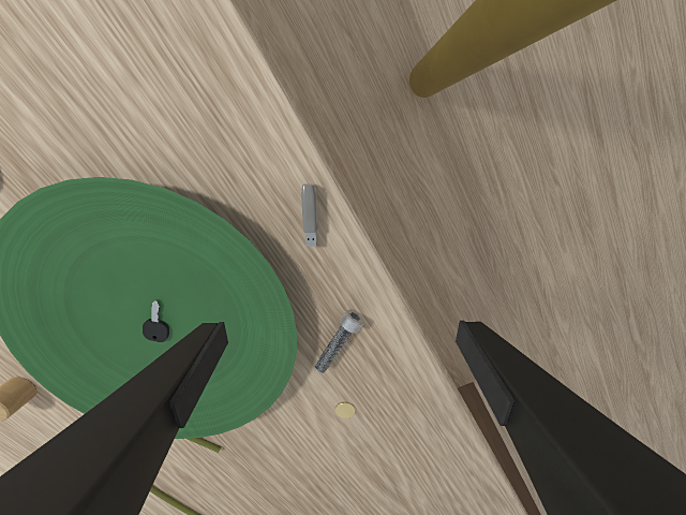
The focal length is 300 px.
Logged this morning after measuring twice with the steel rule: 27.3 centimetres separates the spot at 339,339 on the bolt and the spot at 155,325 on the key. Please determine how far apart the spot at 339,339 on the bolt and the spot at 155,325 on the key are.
27.3 centimetres

